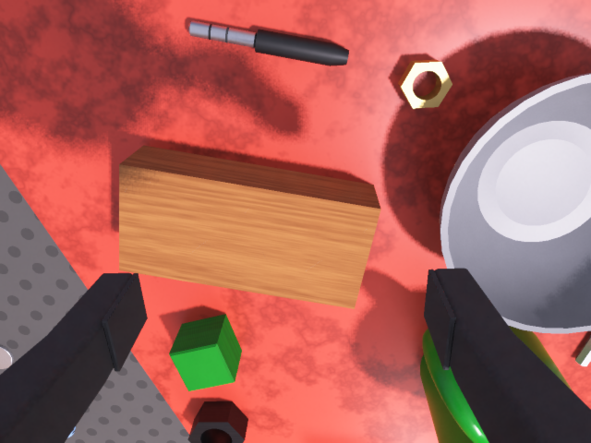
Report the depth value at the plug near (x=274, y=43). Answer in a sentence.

The camera depth at the plug near (x=274, y=43) is 19.8 cm.

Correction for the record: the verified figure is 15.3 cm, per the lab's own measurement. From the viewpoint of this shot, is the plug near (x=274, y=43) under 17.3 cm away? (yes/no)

yes

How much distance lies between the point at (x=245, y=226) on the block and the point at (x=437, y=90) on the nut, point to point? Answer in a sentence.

The 3D distance between the point at (x=245, y=226) on the block and the point at (x=437, y=90) on the nut comes to 8.2 cm.

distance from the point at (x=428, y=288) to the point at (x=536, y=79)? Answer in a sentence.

Measured in 3D, the distance from the point at (x=428, y=288) to the point at (x=536, y=79) is 10.4 cm.

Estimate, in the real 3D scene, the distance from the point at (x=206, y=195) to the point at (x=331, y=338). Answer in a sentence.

Between the point at (x=206, y=195) and the point at (x=331, y=338), the distance is 9.6 cm.

